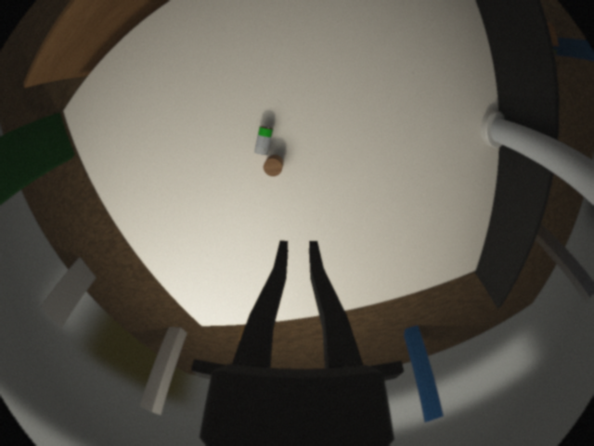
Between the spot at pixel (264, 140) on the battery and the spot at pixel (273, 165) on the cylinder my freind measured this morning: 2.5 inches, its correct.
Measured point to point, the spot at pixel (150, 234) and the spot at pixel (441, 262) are 43.9 inches apart.
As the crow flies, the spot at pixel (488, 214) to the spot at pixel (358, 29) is 29.3 inches.
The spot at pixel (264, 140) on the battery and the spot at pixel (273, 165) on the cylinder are 2.5 inches apart.
